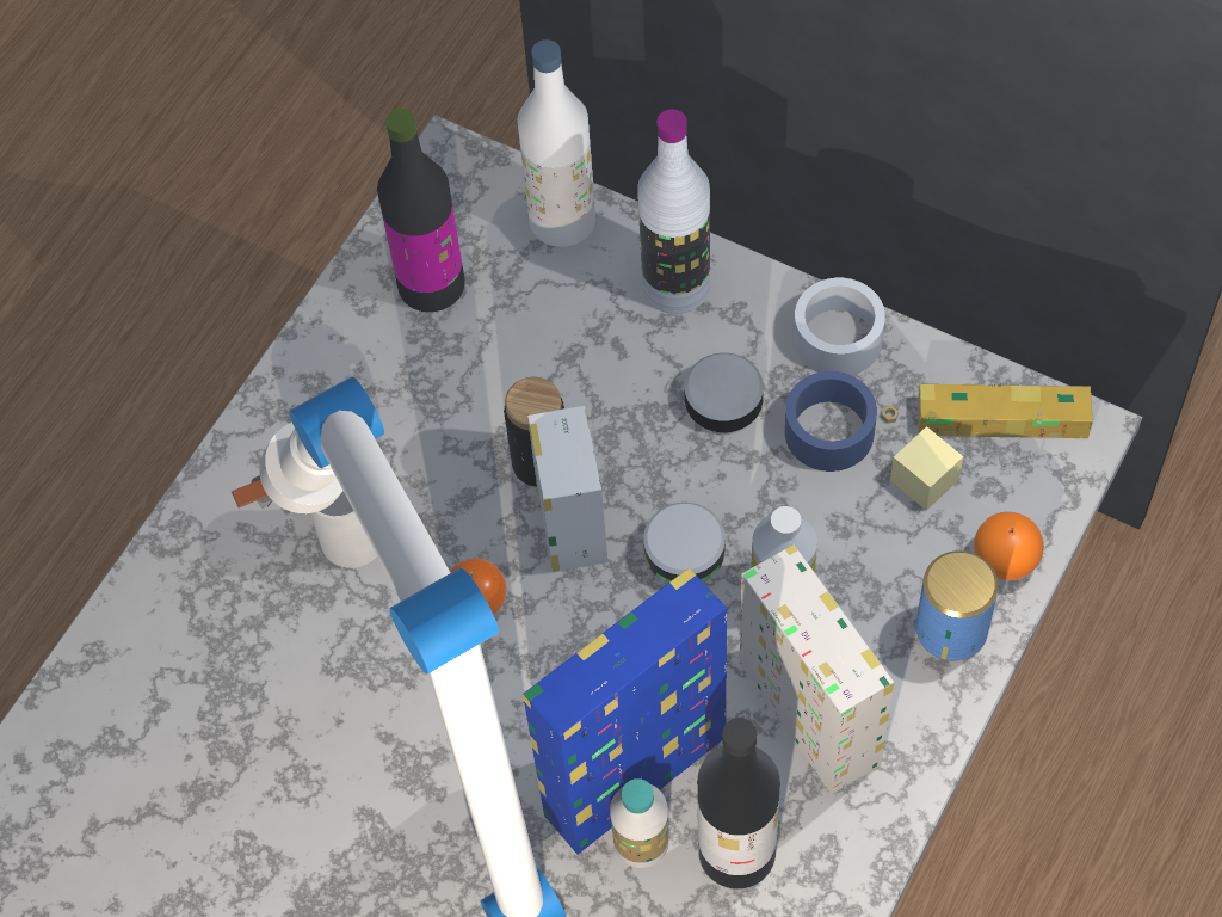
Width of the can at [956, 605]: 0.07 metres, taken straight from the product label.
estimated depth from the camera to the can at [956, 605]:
2.31 metres
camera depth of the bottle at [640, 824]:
2.22 metres
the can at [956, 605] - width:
0.07 metres
